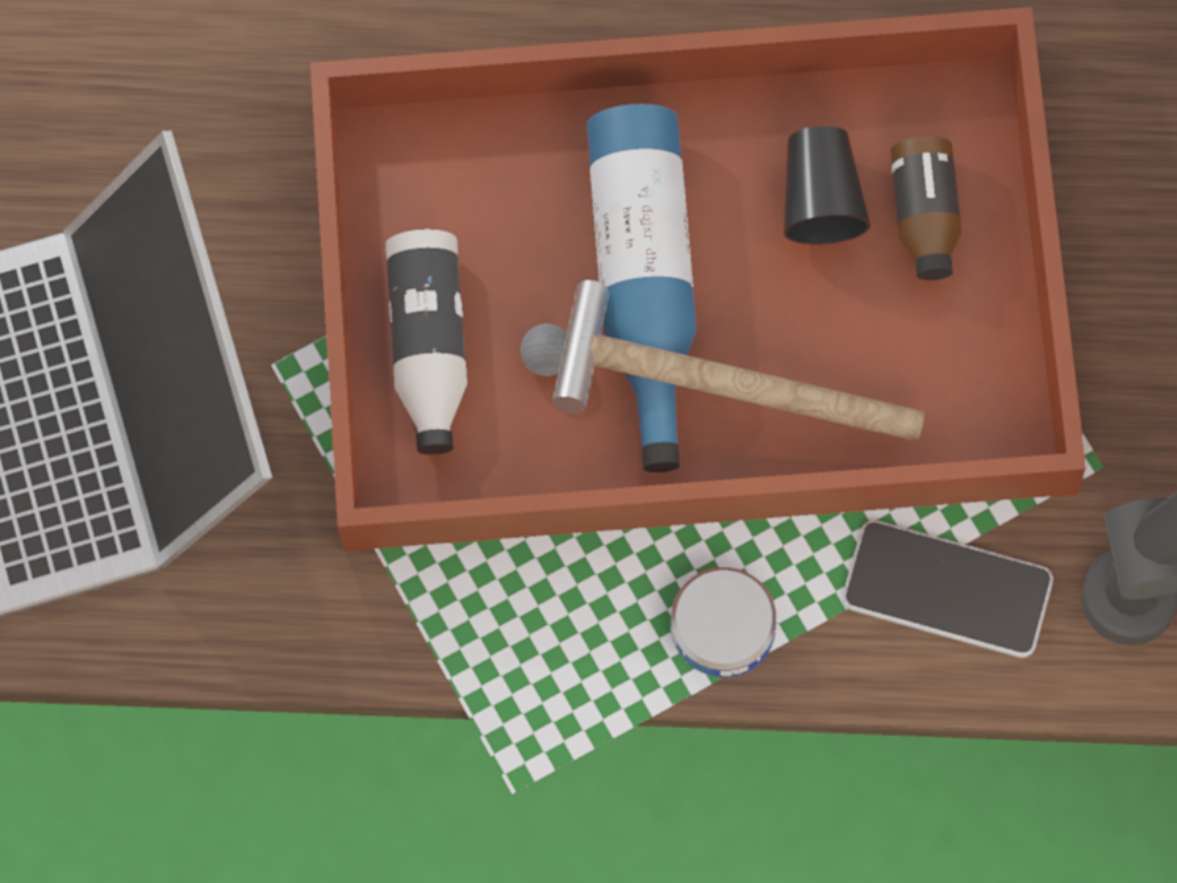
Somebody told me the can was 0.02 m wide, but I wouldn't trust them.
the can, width 0.08 m, roughly.
